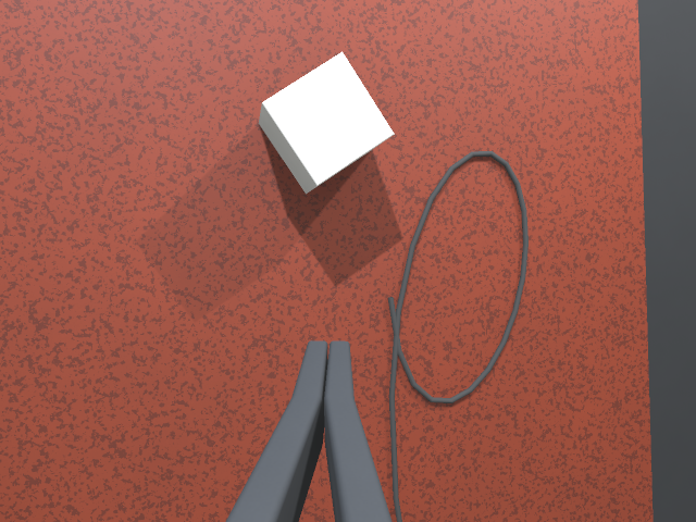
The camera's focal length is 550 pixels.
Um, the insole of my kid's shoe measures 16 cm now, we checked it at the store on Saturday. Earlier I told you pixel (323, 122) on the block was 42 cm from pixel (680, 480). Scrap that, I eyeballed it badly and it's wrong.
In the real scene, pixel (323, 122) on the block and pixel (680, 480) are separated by 32 cm, point to point.
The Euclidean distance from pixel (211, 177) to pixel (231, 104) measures 4 cm.
